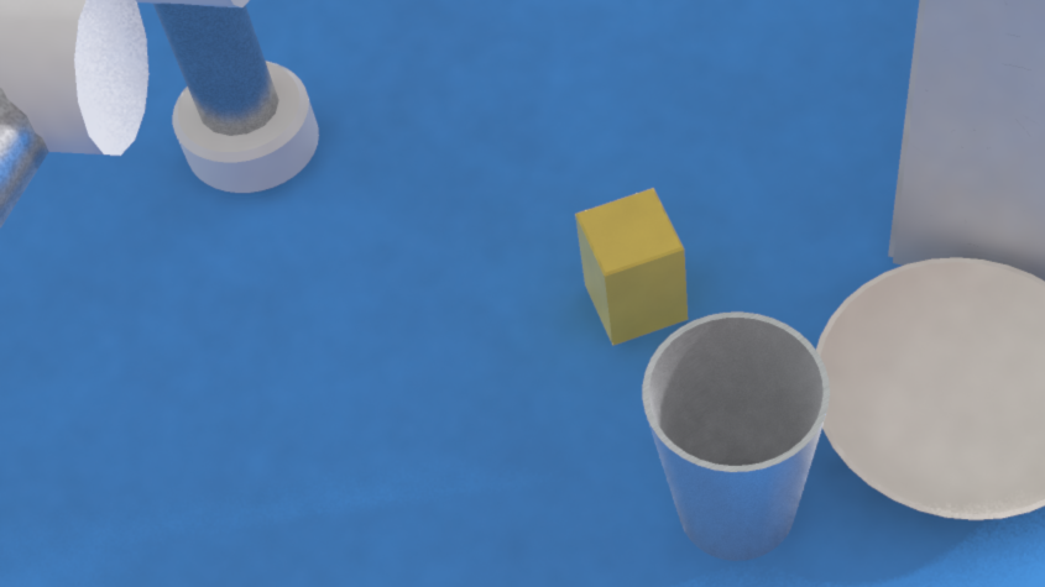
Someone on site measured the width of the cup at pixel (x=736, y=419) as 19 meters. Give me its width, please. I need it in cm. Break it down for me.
19 meters can't be right, so I'll go by the picture.
Depth: about 75.0 cm
Edges: (660, 459), (827, 405)
Size in the image = sqrt((827 - 660)^2 + (459 - 405)^2) = 176 px
Focal length: about 1680 px
True size = depth * size in the image / focal length = 75.0 * 176 / 1680 = 7.9 cm
